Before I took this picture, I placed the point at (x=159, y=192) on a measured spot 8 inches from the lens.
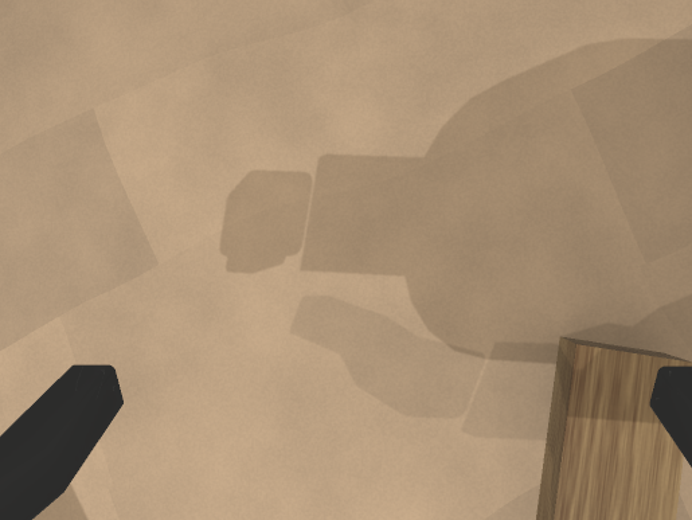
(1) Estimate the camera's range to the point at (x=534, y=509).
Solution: Roughly 7 inches
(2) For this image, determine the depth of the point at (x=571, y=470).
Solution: Roughly 6.2 inches
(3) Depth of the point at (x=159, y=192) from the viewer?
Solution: 8 inches
